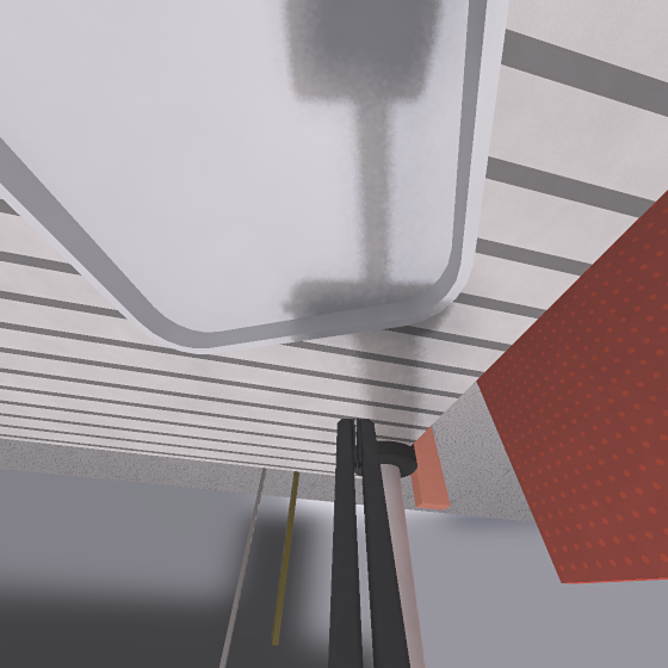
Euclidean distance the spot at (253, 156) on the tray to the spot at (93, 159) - 7.8 centimetres
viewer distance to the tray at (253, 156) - 12.4 centimetres
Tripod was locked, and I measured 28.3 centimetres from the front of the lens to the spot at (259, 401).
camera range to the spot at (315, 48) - 9.9 centimetres
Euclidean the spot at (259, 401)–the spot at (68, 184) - 21.7 centimetres
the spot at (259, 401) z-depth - 28.3 centimetres
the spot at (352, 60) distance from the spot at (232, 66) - 4.7 centimetres
